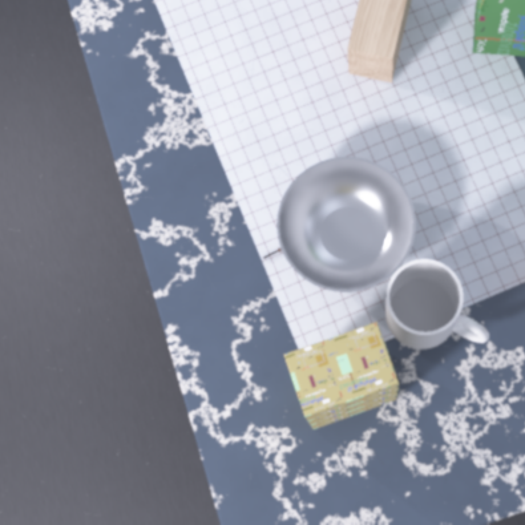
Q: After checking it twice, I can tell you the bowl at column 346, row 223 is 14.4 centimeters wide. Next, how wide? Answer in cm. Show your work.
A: Physical size = 14.4 cm (given)
Answer: 14.4 cm
